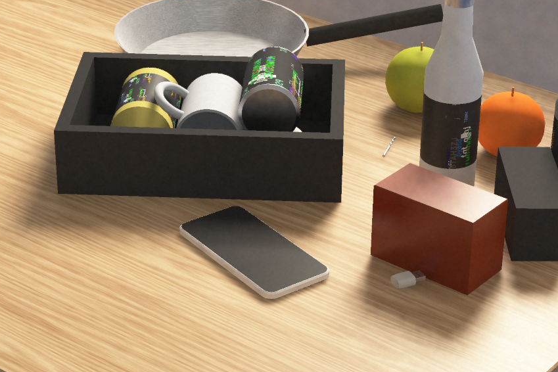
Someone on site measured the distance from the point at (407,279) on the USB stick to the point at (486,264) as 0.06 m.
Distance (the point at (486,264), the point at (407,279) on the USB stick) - 0.06 m
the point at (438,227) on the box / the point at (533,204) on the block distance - 0.08 m
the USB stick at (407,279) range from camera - 1.16 m
